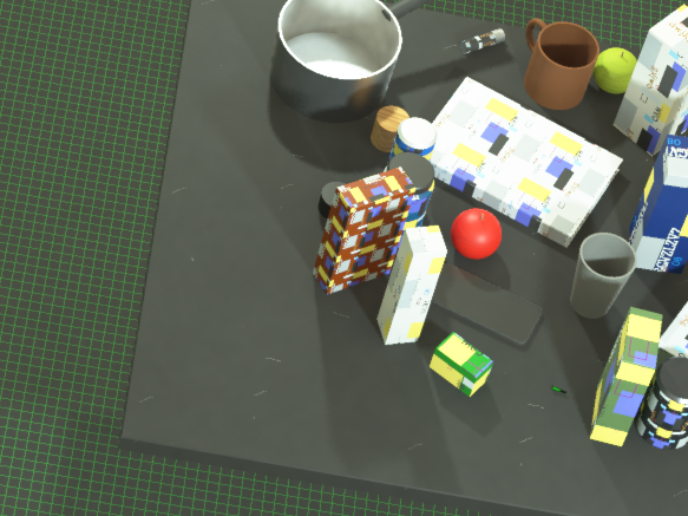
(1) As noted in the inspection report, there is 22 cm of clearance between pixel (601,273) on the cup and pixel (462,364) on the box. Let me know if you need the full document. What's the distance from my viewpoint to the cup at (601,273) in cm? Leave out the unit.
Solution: 338
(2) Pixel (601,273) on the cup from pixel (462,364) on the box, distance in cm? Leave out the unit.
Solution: 22
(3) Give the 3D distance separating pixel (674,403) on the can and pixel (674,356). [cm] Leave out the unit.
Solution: 8
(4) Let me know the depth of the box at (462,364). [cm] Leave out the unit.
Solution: 326
